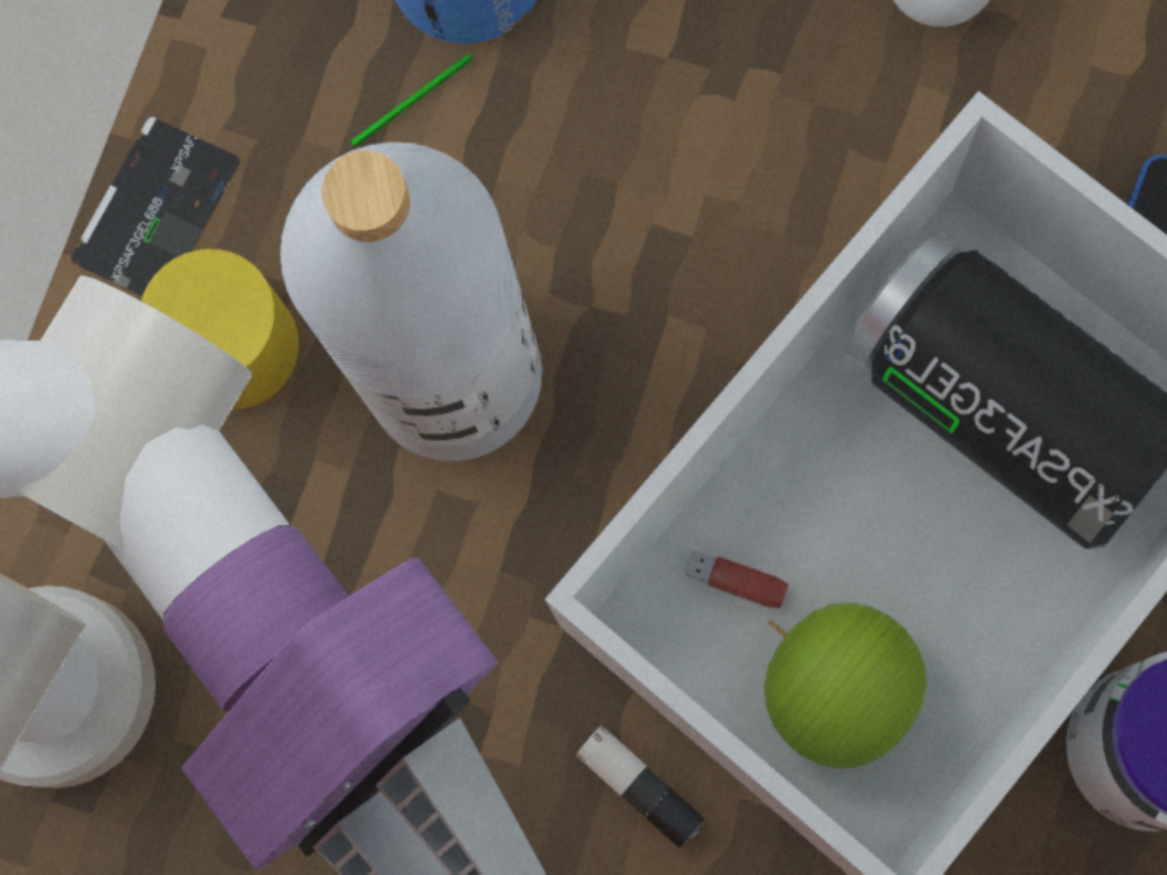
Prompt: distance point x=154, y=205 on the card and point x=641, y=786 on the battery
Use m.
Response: 0.381 m

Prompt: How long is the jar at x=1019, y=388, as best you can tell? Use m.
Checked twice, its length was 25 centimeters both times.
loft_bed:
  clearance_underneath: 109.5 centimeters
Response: 0.25 m

